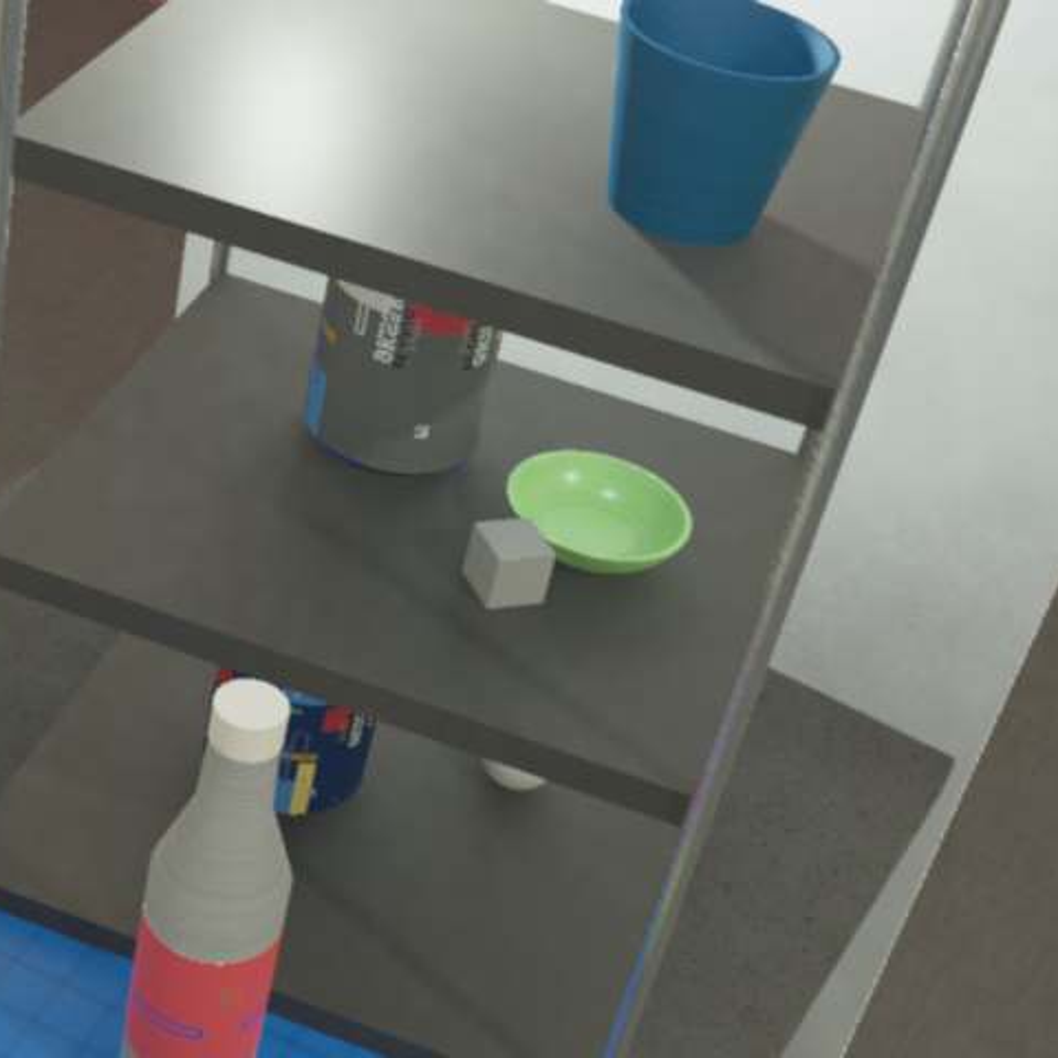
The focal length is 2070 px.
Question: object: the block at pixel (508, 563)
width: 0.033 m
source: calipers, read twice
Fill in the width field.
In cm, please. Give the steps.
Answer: Real size = 3.3 cm (from the question)
There's nothing to calculate: the width is 3.3 cm.
